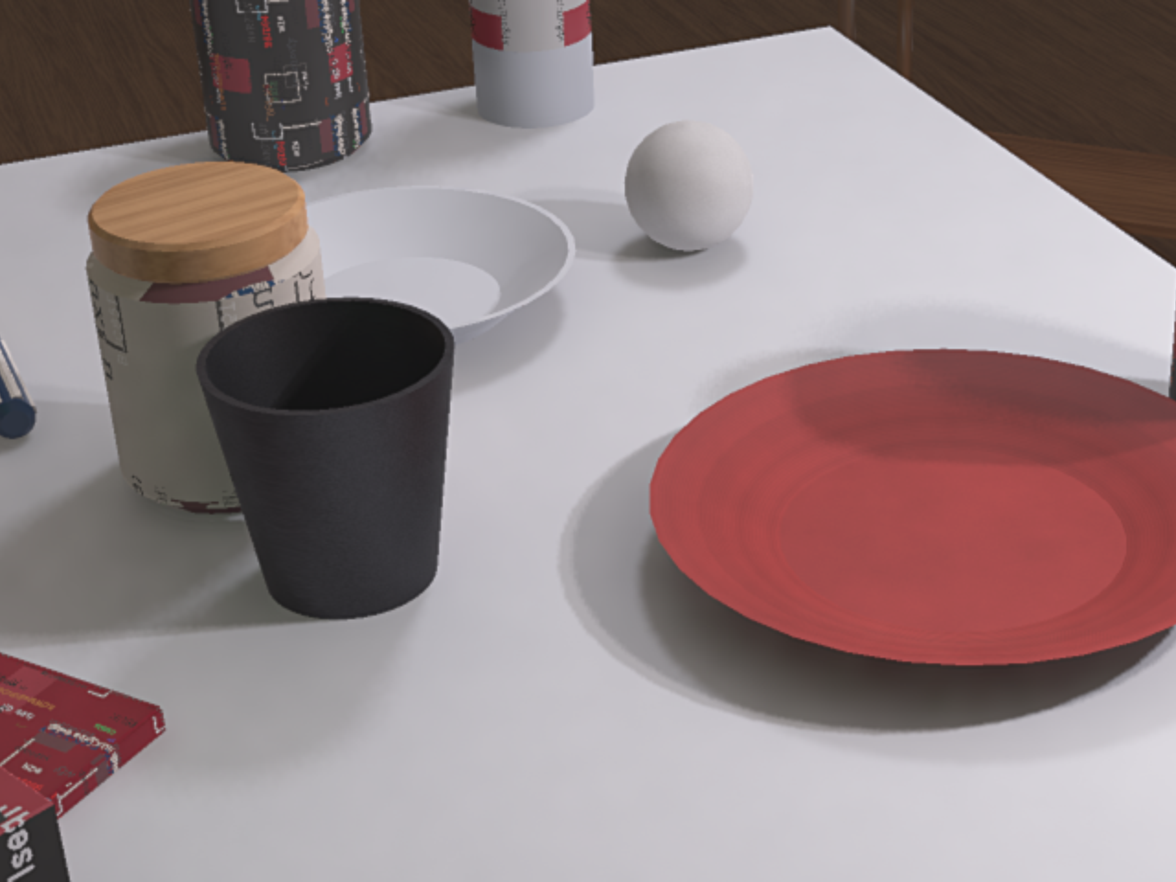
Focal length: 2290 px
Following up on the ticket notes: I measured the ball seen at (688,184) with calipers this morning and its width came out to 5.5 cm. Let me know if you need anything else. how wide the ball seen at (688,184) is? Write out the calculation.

Actual span ≈ 5.5 cm (from the question)
So the width is 5.5 cm.
